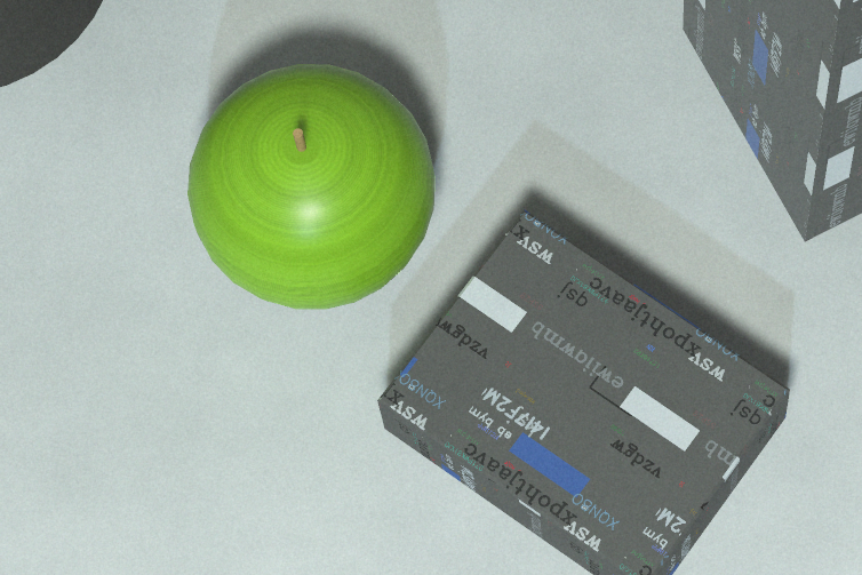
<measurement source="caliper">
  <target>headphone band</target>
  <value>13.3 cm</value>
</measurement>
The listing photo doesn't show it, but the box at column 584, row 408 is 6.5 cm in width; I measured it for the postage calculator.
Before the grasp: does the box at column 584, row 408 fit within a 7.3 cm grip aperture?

yes

